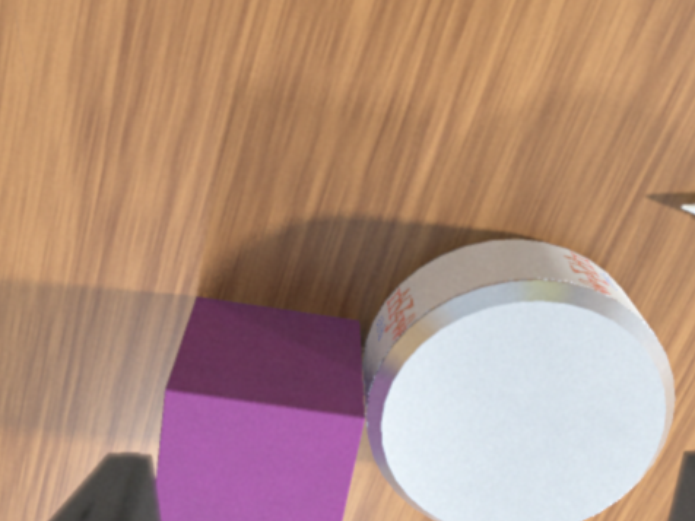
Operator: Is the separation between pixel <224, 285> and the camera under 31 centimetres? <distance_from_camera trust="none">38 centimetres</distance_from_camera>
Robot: Yes.
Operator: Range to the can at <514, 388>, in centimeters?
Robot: 22 centimetres.
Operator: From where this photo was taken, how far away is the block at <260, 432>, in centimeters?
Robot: 20 centimetres.
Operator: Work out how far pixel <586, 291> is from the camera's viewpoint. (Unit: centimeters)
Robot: 21 centimetres.
